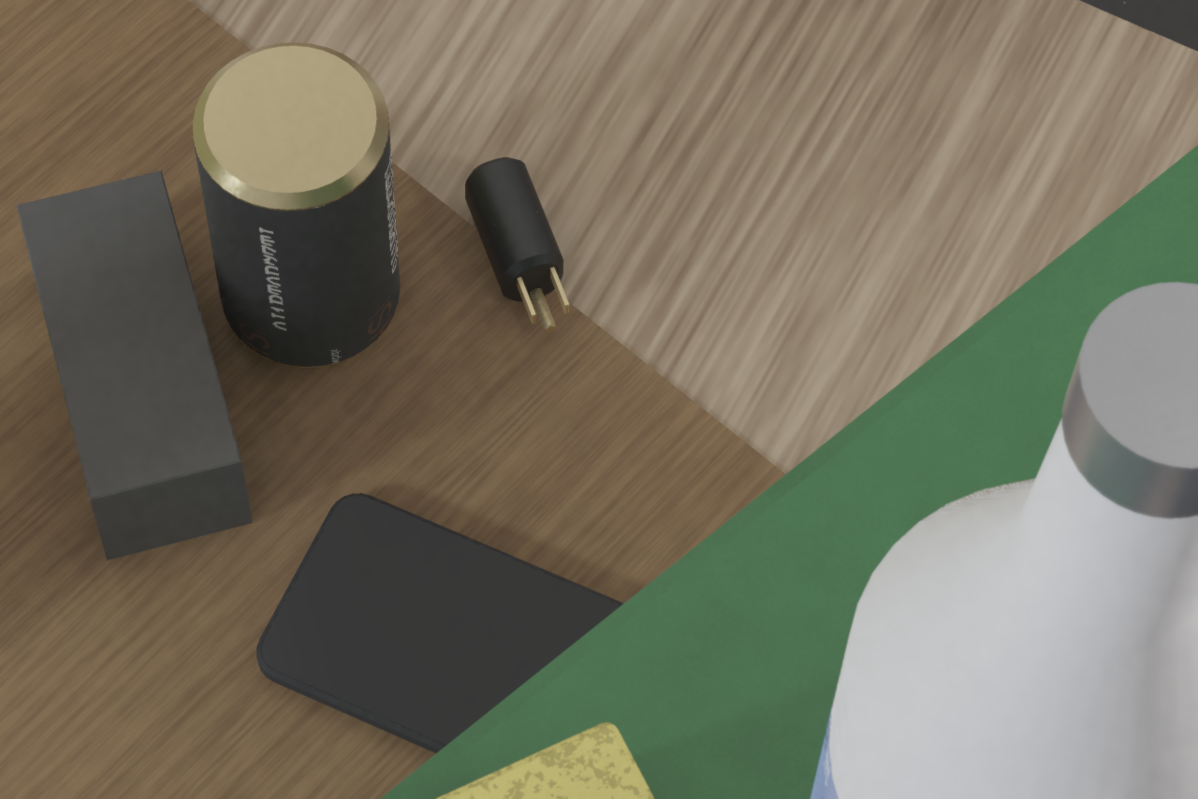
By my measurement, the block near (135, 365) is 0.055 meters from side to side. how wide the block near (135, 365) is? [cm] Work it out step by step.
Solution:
Actual span ≈ 5.5 cm (from the question)
Answer: 5.5 cm
